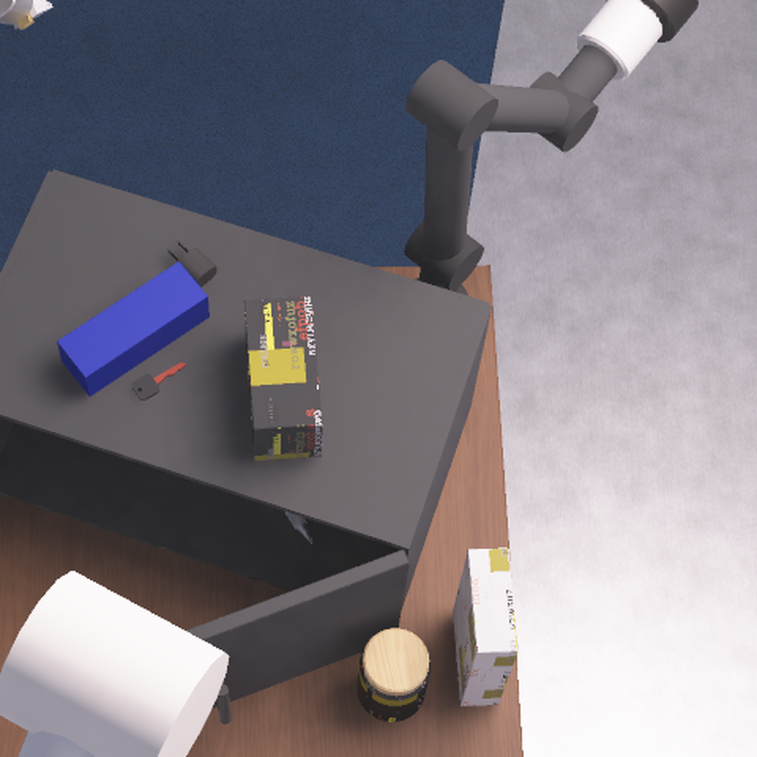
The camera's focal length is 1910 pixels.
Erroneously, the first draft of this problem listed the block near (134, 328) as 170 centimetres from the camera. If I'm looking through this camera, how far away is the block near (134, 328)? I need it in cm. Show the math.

Physical size ~ 14.2 cm
Edge pixels: (70, 370), (197, 285)
Size in the image = sqrt((197 - 70)**2 + (370 - 285)**2) = 153 px
Depth = focal length * physical size / size in the image = 1910 * 14.2 / 153 = 177.3 cm
